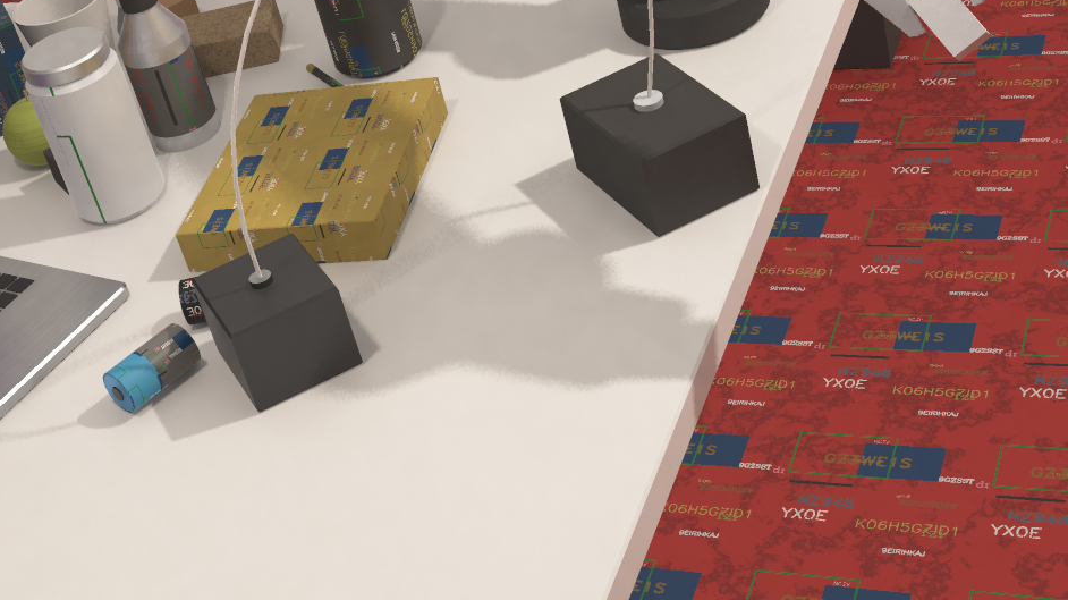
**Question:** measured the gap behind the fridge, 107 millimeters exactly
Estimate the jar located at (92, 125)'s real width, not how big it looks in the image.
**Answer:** about 73 millimeters

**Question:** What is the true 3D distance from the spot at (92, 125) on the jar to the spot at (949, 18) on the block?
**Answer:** about 676 millimeters

